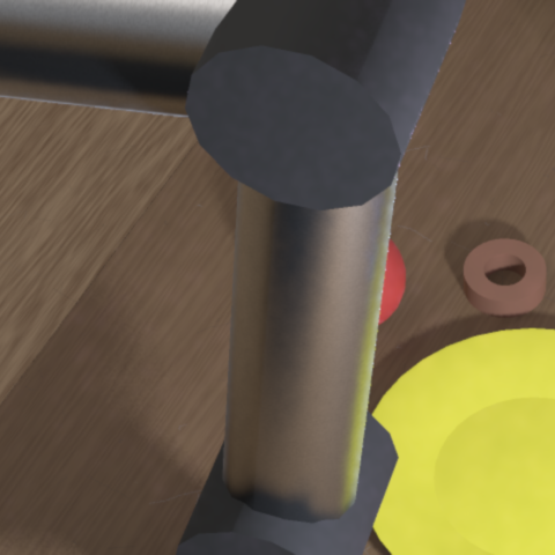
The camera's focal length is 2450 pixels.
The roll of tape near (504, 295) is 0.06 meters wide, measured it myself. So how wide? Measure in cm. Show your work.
True span = 6.0 cm (as stated)
No estimate is needed, so the answer is 6.0 cm.
